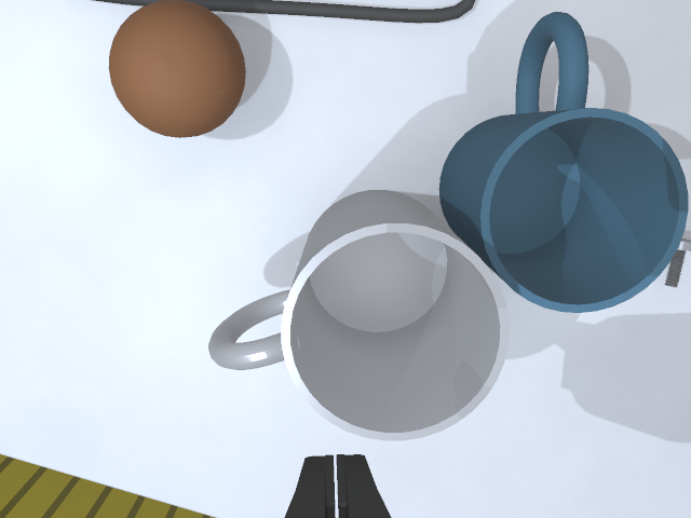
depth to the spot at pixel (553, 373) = 33 cm
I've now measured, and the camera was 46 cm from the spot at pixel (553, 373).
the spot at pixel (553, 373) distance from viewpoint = 46 cm
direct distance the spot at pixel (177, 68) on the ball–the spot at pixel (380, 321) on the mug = 21 cm
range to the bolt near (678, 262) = 43 cm
